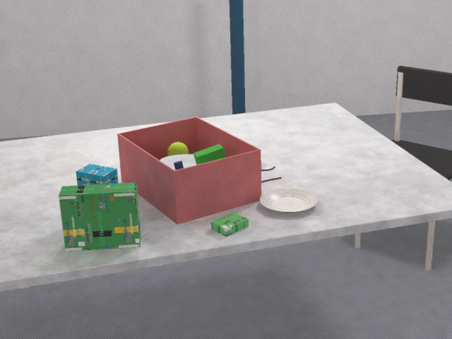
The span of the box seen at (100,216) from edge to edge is 0.21 meters.
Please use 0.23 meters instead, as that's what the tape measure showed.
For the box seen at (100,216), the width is 0.23 meters.
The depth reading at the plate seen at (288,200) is 2.54 meters.
